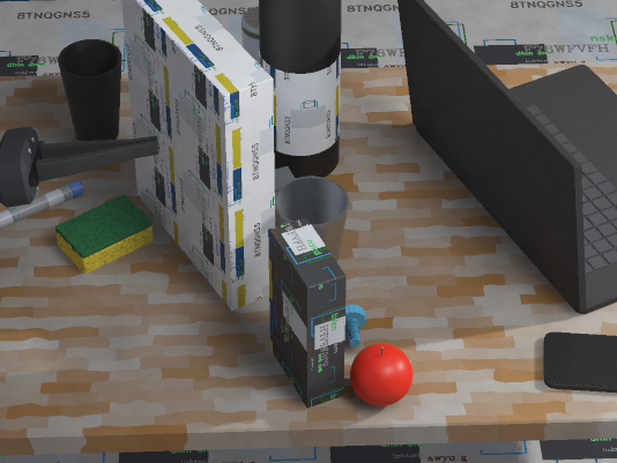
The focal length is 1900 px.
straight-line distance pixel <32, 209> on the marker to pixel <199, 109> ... 1 foot
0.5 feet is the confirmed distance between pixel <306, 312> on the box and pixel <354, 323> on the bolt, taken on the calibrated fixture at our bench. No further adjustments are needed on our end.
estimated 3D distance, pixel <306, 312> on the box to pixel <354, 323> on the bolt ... 0.5 feet
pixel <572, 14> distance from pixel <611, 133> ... 4.2 feet
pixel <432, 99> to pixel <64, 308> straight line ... 1.5 feet
